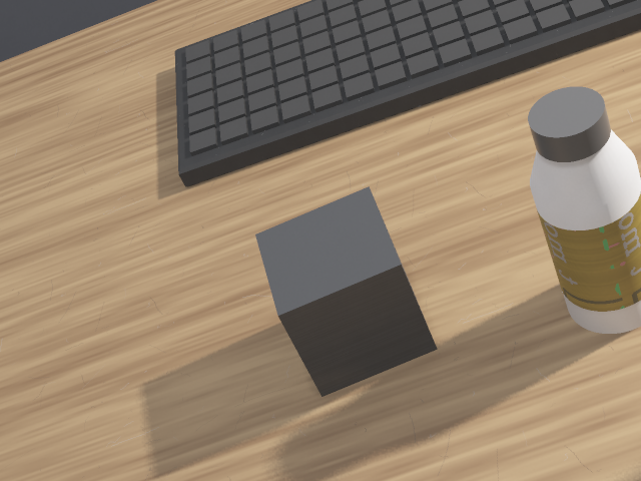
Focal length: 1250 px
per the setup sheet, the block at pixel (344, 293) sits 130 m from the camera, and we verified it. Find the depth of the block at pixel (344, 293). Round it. That 130 m doesn't fit this picture. I'd estimate 0.54 m.
